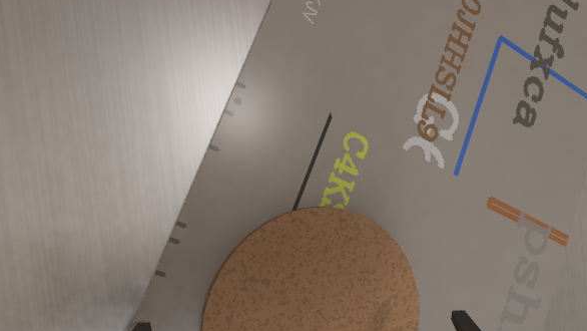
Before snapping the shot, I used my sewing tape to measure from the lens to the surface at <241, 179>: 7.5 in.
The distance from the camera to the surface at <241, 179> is 7.5 in.
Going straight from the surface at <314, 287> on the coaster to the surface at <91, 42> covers 5.8 in.
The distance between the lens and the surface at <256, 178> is 7.6 in.
